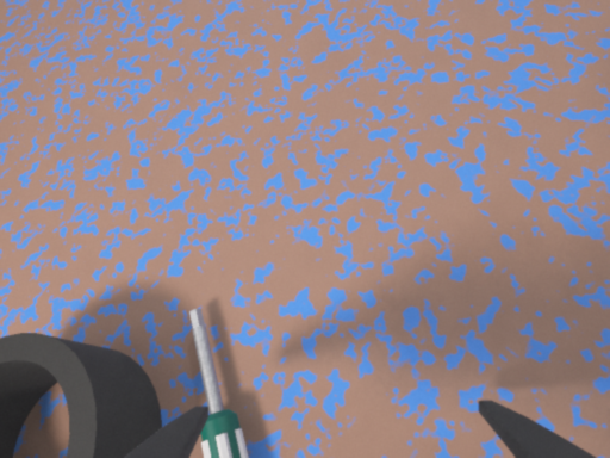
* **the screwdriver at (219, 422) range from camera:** 178mm
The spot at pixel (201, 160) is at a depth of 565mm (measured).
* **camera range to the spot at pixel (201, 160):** 565mm
